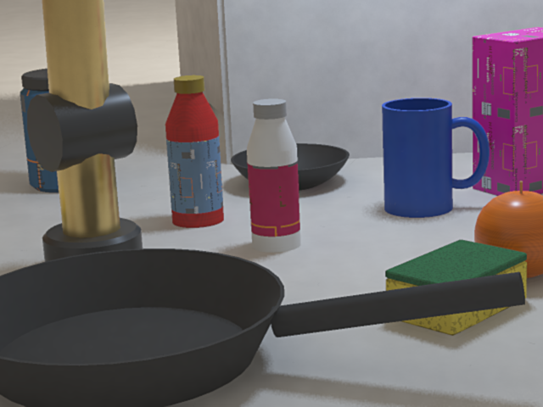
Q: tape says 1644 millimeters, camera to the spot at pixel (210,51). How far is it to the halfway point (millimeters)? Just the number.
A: 822
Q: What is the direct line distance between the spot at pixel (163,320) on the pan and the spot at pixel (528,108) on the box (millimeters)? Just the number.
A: 449
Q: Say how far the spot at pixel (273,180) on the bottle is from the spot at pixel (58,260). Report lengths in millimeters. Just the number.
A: 205
